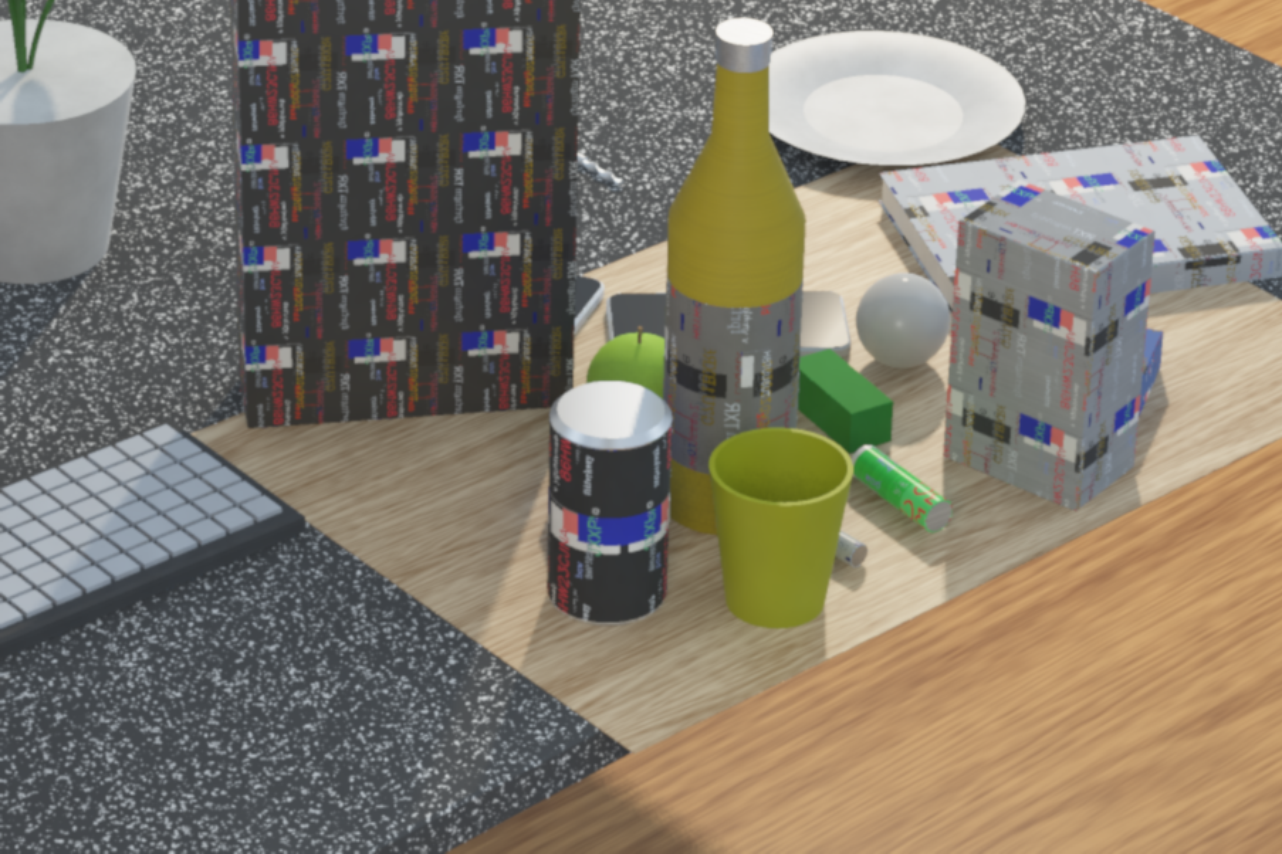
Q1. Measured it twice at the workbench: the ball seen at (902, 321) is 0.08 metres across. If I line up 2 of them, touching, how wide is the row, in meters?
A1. 0.16 metres

